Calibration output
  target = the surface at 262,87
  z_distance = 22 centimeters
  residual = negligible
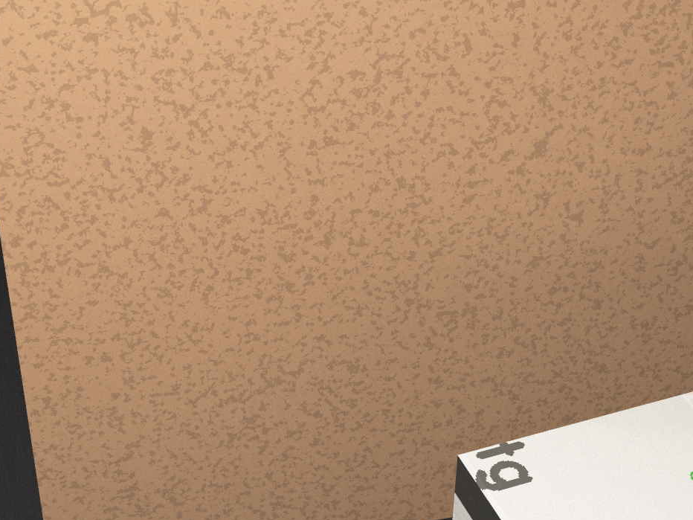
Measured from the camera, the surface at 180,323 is 24.2 centimeters away.
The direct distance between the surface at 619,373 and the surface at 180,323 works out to 8.7 centimeters.
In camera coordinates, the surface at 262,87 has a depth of 22 centimeters.
